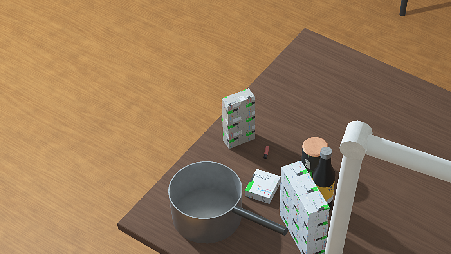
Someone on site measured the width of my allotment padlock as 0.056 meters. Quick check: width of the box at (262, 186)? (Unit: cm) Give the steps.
Depth: about 265.9 cm
Endpoints: (249, 181), (276, 190)
Size in the image = sqrt((276 - 249)^2 + (190 - 181)^2) = 28 px
Focal length: about 940 px
True size = depth * size in the image / focal length = 265.9 * 28 / 940 = 7.9 cm
